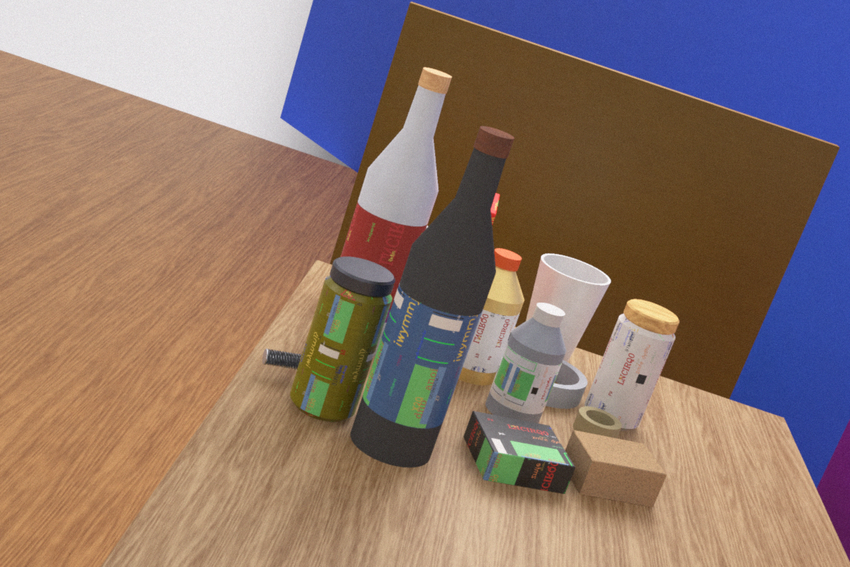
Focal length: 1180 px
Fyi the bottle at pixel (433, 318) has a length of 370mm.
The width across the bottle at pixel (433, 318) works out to 89mm.
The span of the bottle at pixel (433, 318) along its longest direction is 370mm.
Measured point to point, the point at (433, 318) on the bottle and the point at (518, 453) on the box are 200mm apart.
